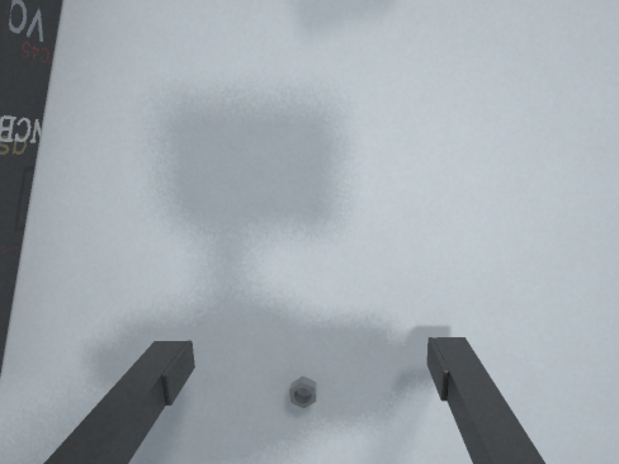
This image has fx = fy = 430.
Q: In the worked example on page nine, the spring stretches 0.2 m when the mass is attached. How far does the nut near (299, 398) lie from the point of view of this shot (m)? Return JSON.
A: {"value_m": 0.163}
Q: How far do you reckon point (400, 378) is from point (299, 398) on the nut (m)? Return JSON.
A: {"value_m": 0.039}
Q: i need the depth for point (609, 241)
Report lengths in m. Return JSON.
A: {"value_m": 0.142}
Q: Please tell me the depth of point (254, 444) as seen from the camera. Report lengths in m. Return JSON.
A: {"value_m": 0.171}
